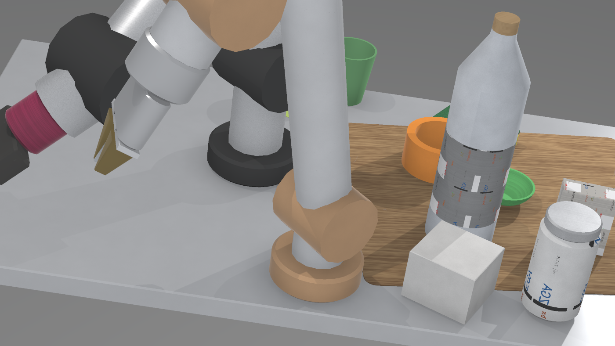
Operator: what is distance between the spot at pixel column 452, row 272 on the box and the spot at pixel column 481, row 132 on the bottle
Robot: Close to 0.17m.
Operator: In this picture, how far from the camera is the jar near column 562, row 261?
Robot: Somewhere near 1.52m.
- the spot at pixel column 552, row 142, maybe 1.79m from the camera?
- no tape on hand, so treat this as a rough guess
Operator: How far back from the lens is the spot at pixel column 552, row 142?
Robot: Looks like 1.92m.
